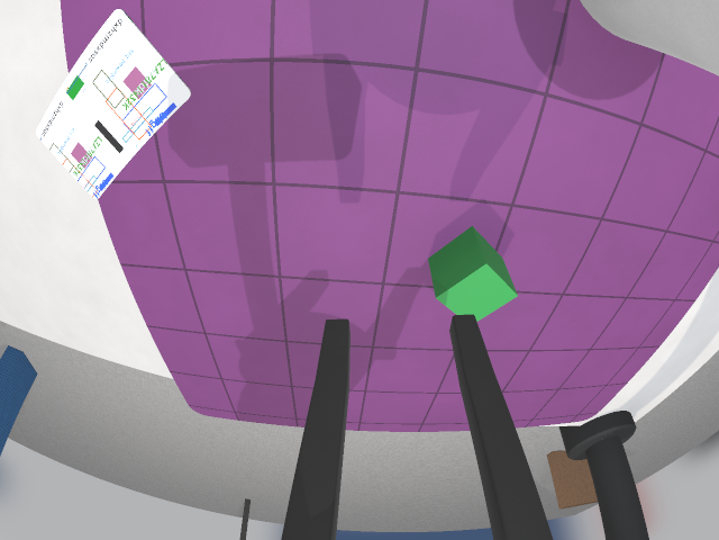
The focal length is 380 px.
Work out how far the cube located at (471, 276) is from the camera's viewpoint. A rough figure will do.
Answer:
16 cm
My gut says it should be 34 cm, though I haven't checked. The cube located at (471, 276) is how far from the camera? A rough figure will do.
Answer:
16 cm
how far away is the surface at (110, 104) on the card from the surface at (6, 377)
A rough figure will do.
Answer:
223 cm
